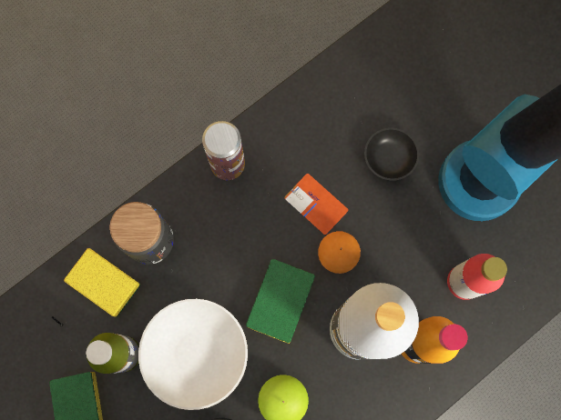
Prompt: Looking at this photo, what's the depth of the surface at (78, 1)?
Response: Roughly 199.9 centimeters from the viewpoint.

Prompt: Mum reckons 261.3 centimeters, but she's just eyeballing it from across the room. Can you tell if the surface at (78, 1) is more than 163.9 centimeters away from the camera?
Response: yes

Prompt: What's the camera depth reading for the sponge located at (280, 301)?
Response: Estimated at 106.9 centimeters.

